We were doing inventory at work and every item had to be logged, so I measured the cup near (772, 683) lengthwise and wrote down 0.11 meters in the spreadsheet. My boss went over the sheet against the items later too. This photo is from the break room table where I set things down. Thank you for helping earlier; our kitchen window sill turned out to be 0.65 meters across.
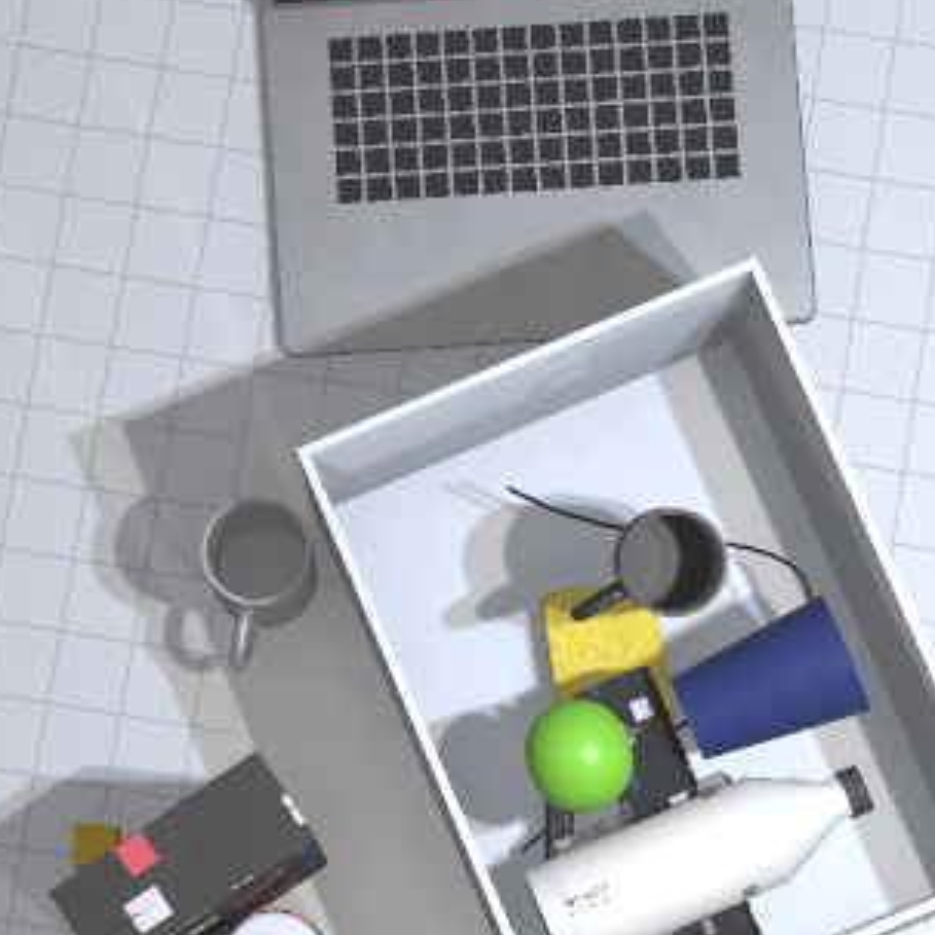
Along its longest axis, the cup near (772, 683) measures 0.11 meters.
